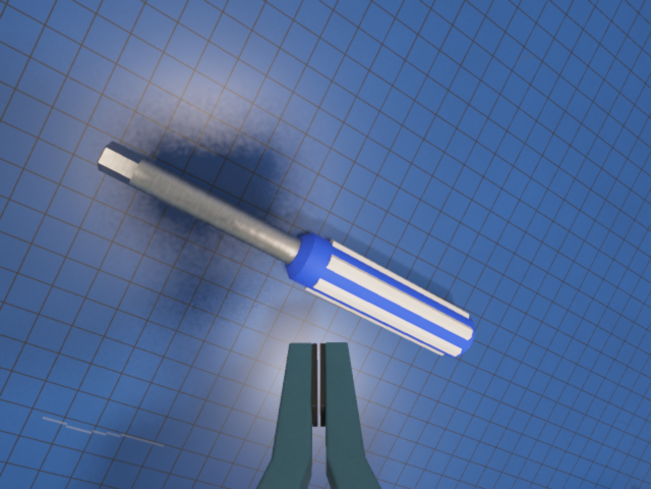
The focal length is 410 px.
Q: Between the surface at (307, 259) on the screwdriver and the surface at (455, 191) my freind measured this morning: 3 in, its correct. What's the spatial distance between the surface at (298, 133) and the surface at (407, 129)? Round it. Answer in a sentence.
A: I get 2 in.
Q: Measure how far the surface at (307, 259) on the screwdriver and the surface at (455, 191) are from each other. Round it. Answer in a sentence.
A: I get 3 in.
